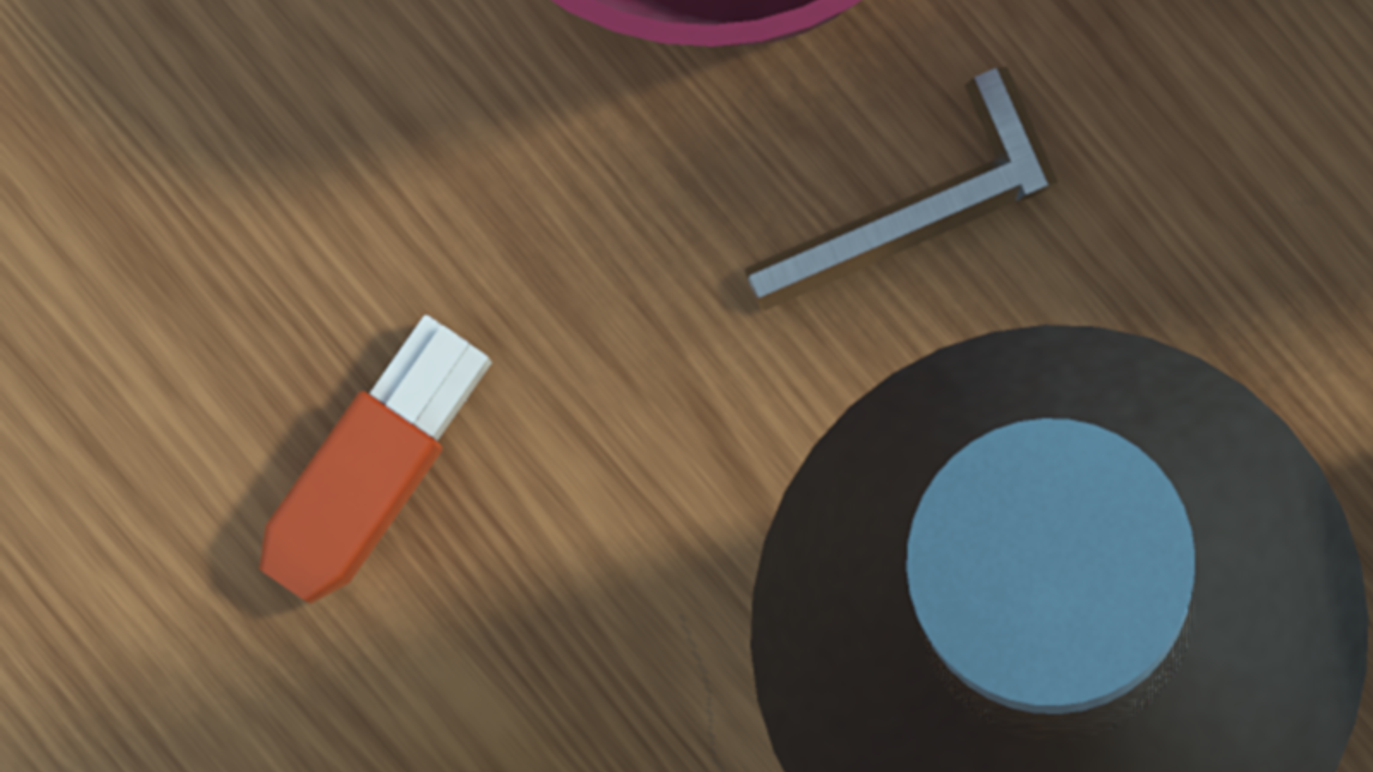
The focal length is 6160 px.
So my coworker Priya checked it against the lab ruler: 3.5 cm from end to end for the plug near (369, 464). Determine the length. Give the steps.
Physical size = 3.5 cm (your figure)
So the length is 3.5 cm.
